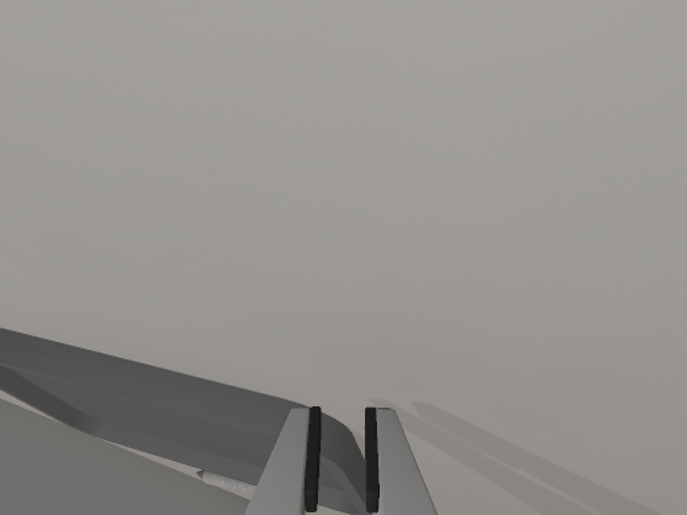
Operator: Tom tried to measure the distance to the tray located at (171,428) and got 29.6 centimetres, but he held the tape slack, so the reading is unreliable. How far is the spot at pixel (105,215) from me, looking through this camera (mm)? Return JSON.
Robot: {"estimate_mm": 89}
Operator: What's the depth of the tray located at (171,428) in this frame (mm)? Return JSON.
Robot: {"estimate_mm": 233}
